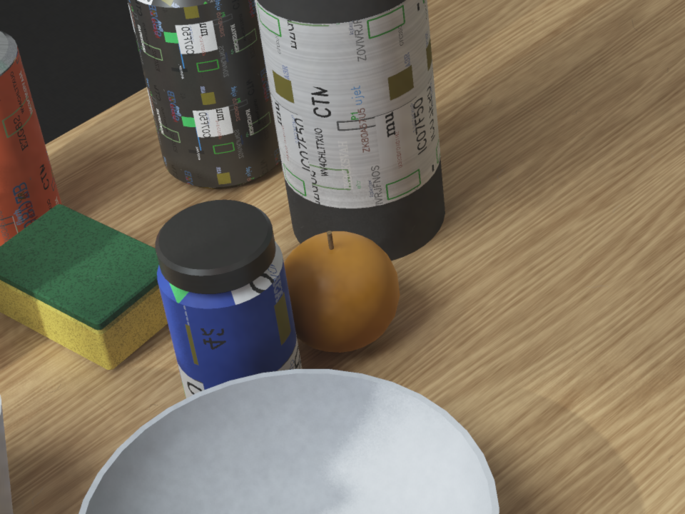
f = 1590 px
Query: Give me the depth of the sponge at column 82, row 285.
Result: 83 cm.
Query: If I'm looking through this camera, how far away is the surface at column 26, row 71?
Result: 223 cm.
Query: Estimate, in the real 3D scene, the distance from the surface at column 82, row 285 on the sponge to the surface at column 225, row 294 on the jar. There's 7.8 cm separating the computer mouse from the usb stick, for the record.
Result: 13 cm.
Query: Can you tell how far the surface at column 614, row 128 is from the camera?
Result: 95 cm.
